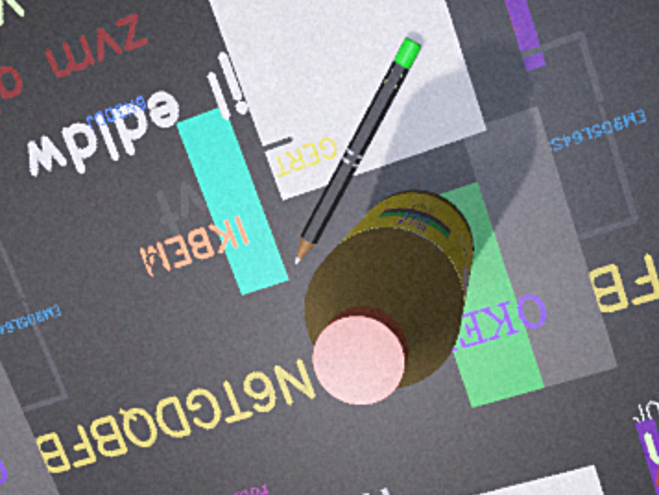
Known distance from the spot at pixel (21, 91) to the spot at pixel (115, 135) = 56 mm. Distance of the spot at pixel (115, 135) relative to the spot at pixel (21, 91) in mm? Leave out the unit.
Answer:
56
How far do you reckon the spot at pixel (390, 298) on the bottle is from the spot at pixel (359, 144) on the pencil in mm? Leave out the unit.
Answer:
163
